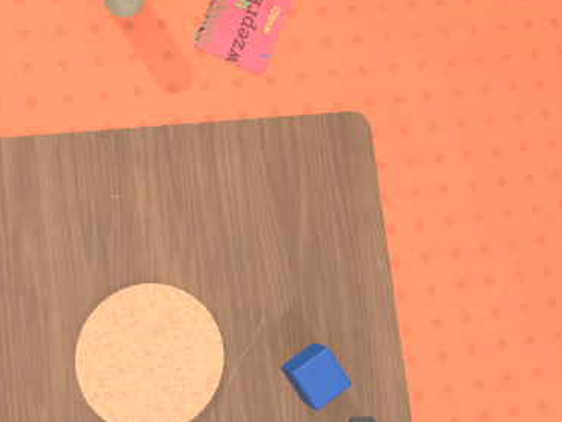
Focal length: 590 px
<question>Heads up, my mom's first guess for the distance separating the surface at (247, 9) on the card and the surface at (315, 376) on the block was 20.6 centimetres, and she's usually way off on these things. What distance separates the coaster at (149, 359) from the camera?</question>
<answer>Approximately 37.7 centimetres.</answer>
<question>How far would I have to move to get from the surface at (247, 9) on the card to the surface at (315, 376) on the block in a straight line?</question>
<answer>Approximately 26.1 centimetres.</answer>
